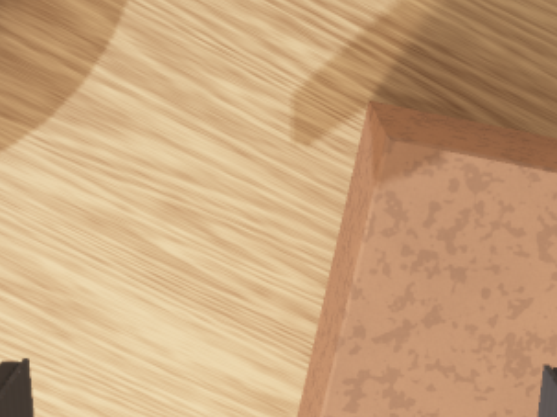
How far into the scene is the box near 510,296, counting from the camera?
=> approx. 155 mm
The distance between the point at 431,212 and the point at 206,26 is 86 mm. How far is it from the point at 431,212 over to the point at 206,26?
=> 86 mm
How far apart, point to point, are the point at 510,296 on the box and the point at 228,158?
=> approx. 90 mm
